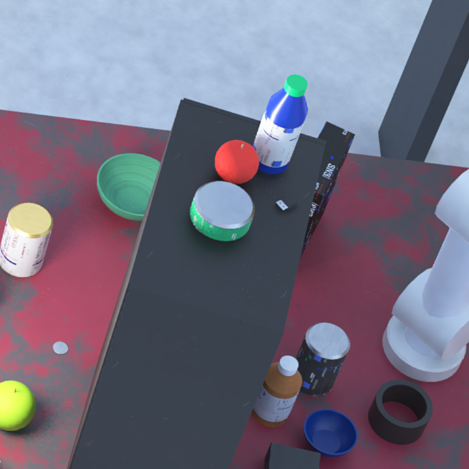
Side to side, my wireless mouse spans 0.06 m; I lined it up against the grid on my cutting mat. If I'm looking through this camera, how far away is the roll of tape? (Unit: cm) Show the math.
Physical span ≈ 9.4 cm
Opposite edges: (374, 399), (426, 425)
Apparent span = √((426 - 374)² + (425 - 399)²) = 58 px
Focal length ≈ 2460 px
Depth = focal length × physical span / apparent span = 2460 × 9.4 / 58 = 398.7 cm
